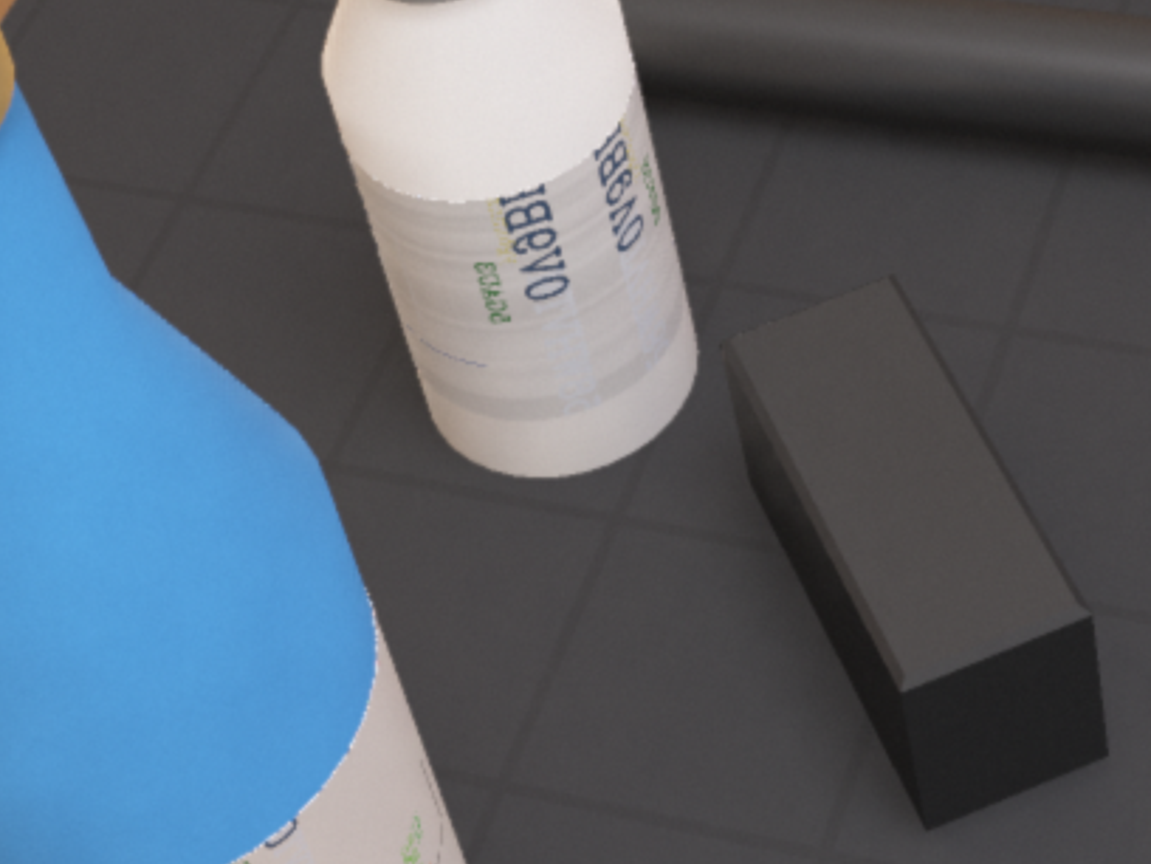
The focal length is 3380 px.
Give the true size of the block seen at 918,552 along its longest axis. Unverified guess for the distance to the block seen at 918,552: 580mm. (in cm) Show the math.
Depth: about 51.9 cm
Edge pixels: (800, 310), (1040, 784)
Apparent size = sqrt((1040 - 800)^2 + (784 - 310)^2) = 531 px
True size = depth * apparent size / focal length = 51.9 * 531 / 3380 = 8.2 cm
